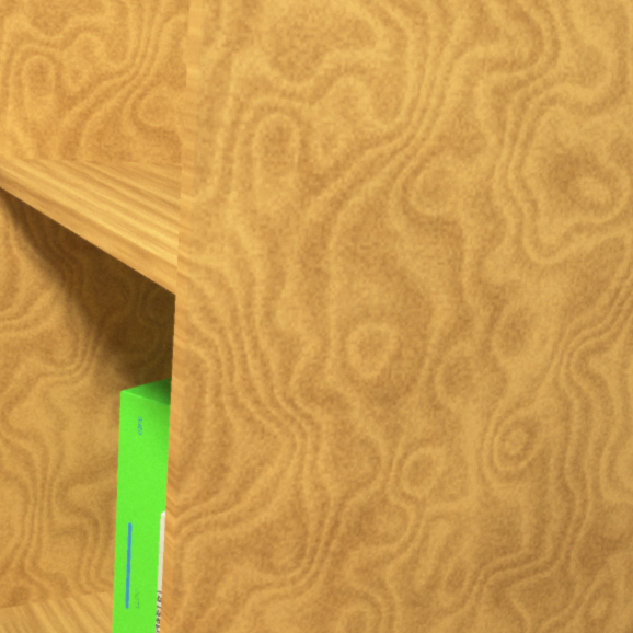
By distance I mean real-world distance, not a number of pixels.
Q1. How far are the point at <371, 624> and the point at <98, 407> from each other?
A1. 31.6 cm

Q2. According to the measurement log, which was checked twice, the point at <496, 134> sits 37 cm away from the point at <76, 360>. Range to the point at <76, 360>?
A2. 77 cm

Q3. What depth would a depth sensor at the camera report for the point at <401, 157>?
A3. 47.7 cm

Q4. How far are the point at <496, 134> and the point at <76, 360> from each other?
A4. 37 cm

